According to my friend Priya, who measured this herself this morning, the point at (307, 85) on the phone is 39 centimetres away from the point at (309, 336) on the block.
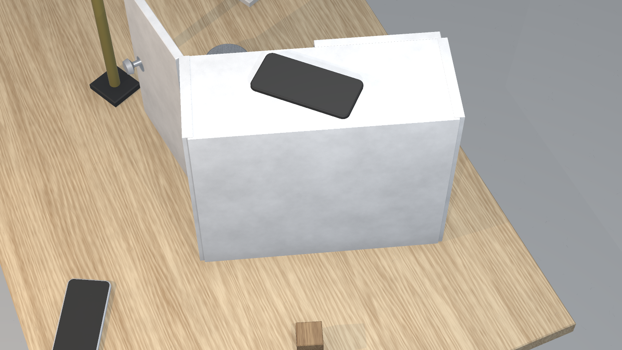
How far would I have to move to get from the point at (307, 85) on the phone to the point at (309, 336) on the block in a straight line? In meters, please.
0.39
